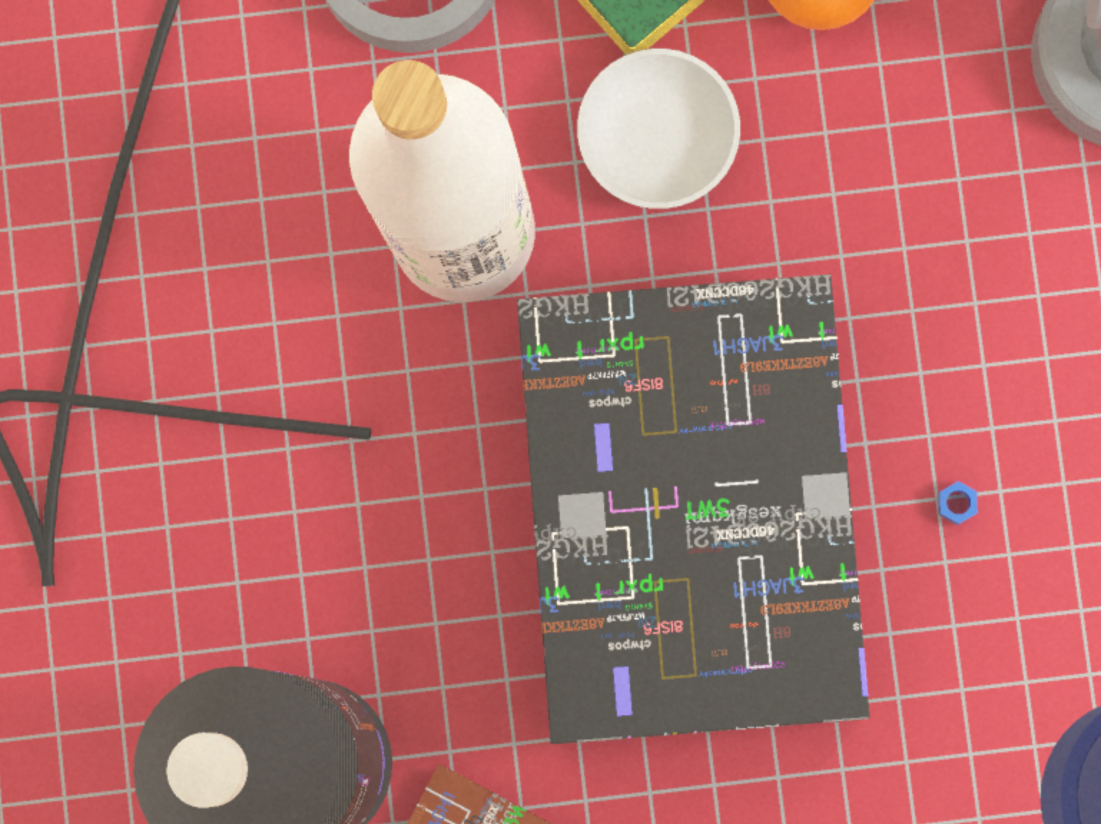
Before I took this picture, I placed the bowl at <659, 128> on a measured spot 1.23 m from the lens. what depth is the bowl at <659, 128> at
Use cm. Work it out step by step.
Distance from the camera = 123.0 cm (given)
So the depth is 123.0 cm.
